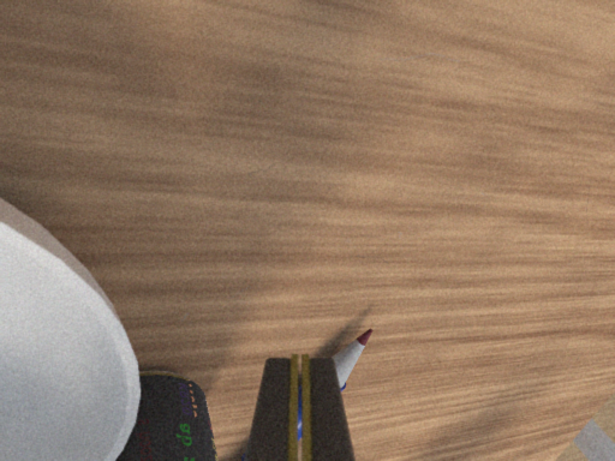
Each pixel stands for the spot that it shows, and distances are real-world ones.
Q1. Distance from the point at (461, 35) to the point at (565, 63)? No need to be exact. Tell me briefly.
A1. I'd say 2 in.

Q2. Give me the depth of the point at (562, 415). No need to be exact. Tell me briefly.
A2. Looks like 14 in.

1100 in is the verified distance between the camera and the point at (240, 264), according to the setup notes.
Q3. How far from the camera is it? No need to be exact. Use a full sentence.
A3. I think there's been a mix-up: it looks like 7 in, not 1100 in.

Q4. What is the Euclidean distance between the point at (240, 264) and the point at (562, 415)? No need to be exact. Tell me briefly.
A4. Around 12 in, point to point.

